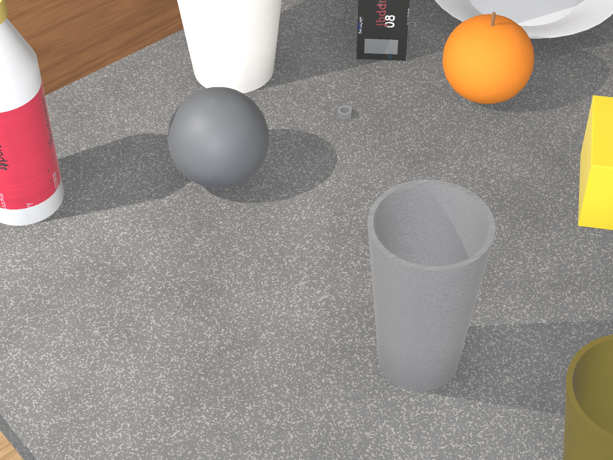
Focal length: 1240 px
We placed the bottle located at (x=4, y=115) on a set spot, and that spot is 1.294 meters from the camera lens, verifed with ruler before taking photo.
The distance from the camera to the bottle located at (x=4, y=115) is 1.294 meters.
